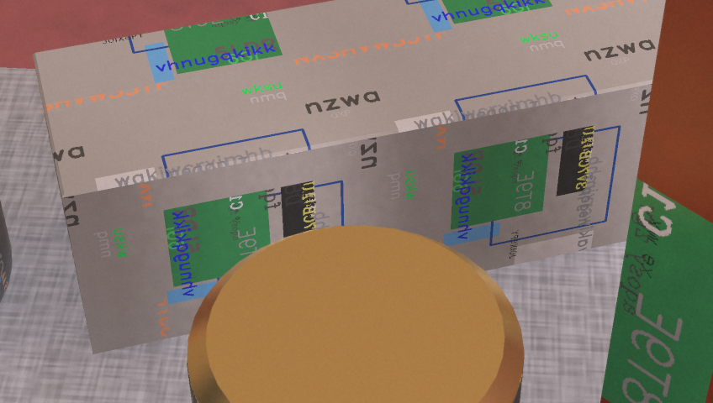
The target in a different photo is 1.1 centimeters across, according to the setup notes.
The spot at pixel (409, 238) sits 32.1 centimeters from the camera.
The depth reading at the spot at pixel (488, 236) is 47.3 centimeters.
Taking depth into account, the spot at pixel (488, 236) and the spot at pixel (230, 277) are 17.2 centimeters apart.
